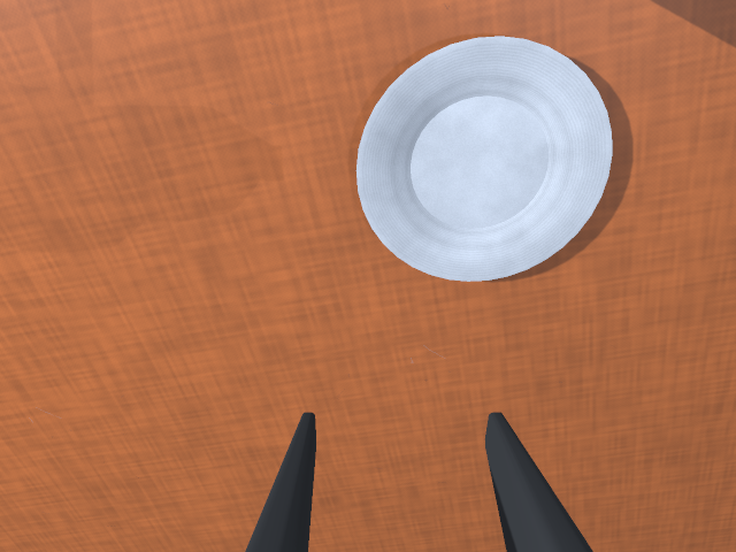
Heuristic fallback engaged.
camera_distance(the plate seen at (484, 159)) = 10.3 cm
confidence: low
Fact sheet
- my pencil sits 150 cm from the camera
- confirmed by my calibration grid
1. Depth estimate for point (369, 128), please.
30.9 cm.
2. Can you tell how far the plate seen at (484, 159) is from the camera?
33.1 cm.
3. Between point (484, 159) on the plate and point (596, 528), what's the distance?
39.3 cm.
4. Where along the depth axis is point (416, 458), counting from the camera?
47.1 cm.
